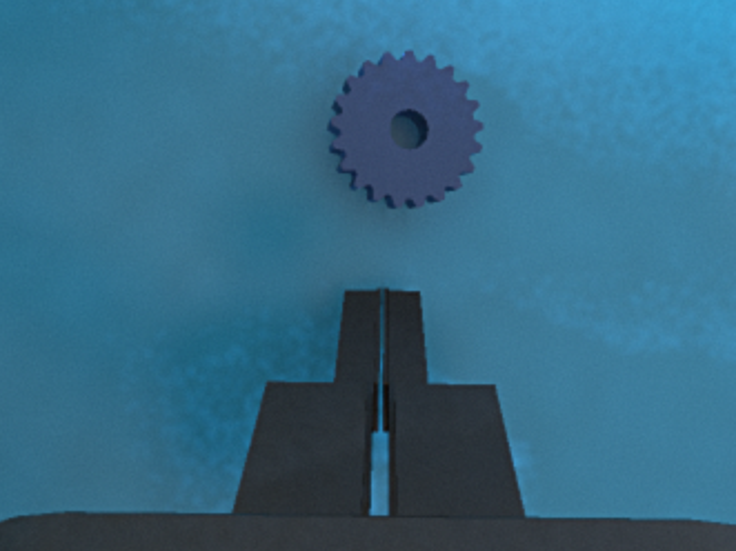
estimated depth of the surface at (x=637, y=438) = 5.8 inches.
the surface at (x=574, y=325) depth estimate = 5.6 inches.
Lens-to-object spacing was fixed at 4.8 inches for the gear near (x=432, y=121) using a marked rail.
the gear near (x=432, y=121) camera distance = 4.8 inches.
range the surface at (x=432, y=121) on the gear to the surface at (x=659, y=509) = 4.5 inches.
